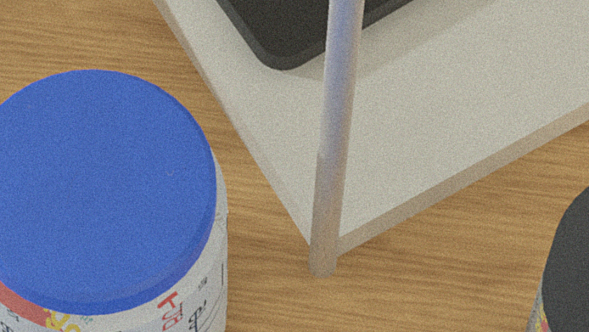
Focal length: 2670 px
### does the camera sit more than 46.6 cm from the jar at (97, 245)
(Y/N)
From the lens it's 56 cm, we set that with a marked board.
Y.

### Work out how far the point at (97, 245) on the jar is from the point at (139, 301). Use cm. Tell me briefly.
1.5 cm

